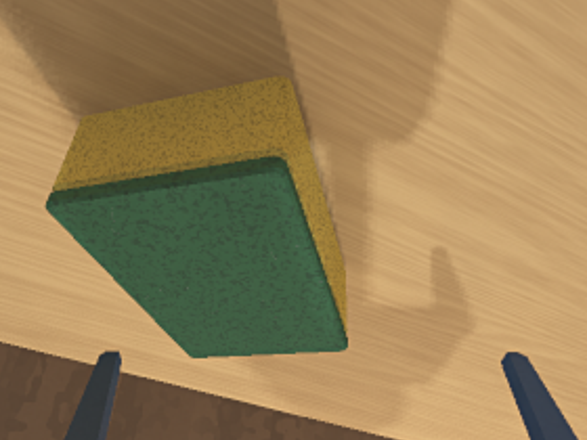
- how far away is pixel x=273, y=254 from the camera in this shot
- Roughly 0.159 metres.
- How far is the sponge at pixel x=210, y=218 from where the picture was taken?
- Roughly 0.145 metres.
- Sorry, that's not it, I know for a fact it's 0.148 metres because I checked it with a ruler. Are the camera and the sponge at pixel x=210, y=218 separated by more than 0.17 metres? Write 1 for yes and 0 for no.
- 0
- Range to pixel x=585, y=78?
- Roughly 0.157 metres.
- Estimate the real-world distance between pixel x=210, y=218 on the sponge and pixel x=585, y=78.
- Roughly 0.118 metres.
